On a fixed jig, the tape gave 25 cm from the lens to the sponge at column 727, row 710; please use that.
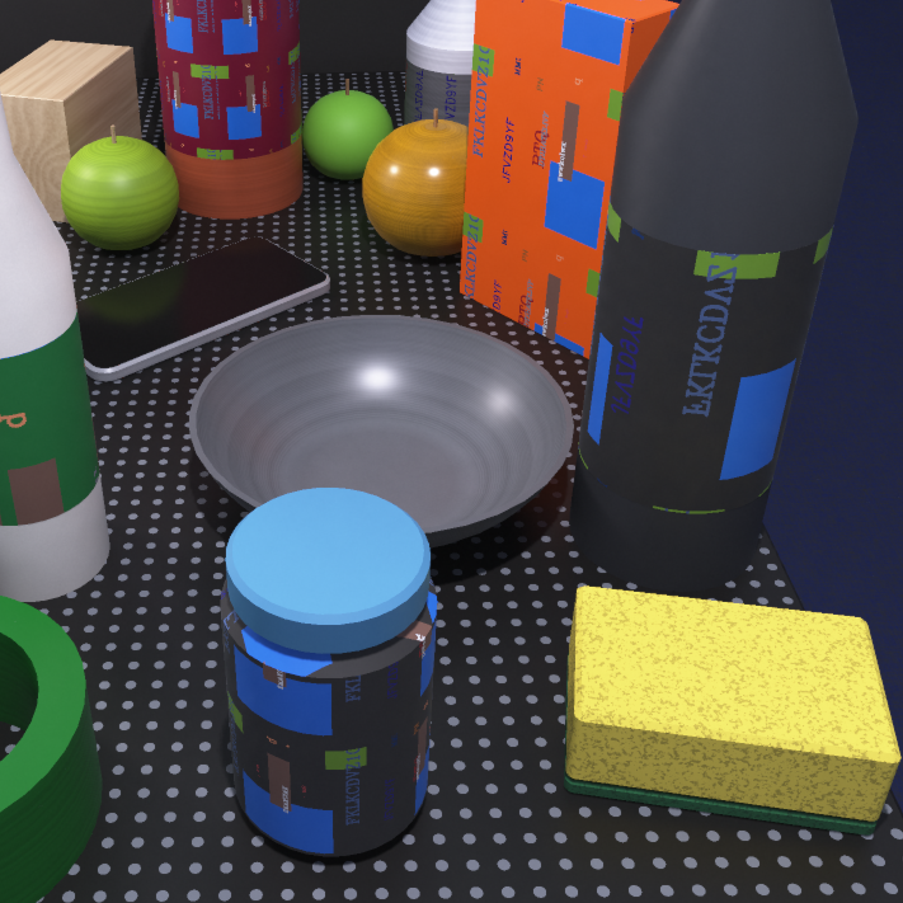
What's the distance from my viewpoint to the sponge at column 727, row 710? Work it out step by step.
Depth: about 25.0 cm, as given
Answer: 25.0 cm
